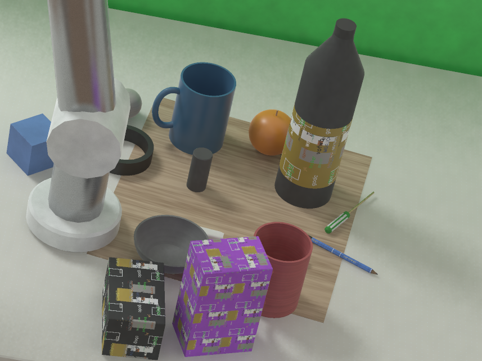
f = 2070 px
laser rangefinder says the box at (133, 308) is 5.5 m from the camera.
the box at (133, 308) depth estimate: 5.5 m
